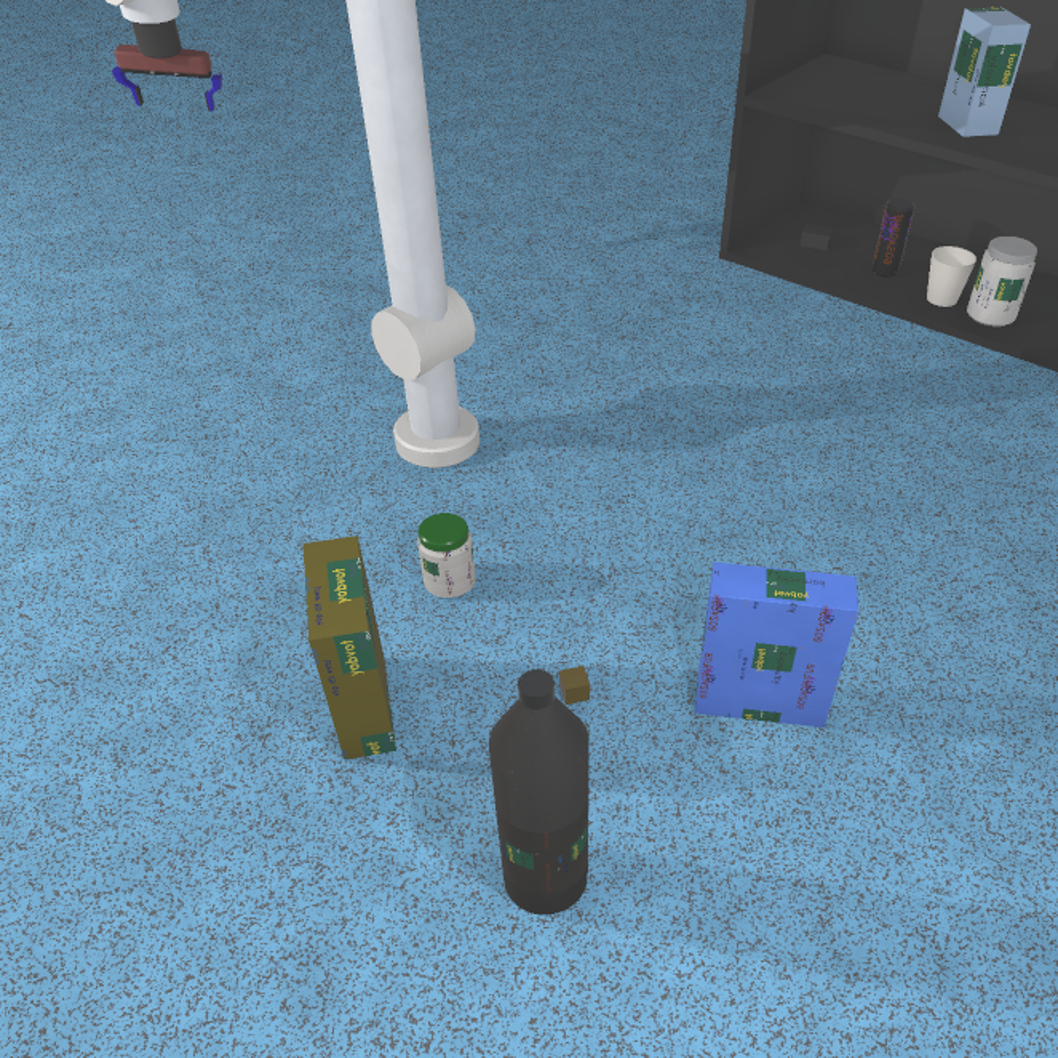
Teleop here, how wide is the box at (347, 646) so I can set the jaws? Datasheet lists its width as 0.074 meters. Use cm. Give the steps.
Real size ≈ 7.4 cm (given)
Answer: 7.4 cm
